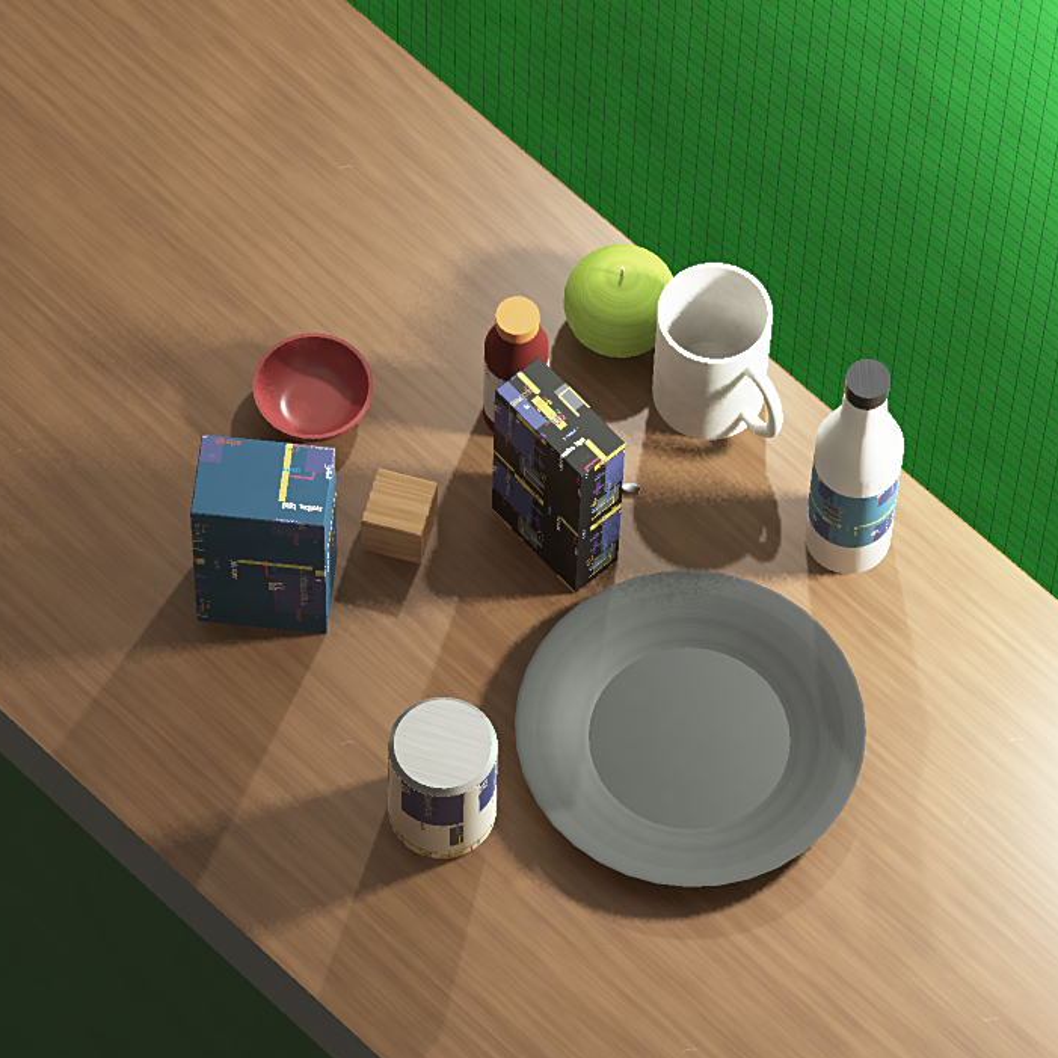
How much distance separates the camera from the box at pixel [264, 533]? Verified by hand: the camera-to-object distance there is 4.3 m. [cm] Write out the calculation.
Distance = 430.0 cm (your figure)
So the depth is 430.0 cm.
